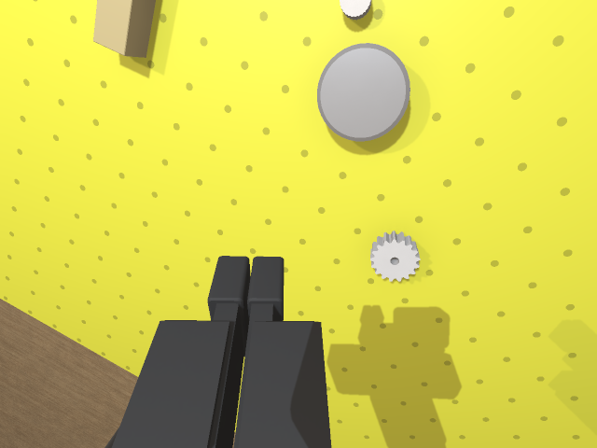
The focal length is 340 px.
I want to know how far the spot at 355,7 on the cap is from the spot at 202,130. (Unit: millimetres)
205
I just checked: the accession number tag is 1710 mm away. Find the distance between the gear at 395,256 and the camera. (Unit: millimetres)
379
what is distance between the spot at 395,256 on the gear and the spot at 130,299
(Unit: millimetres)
408
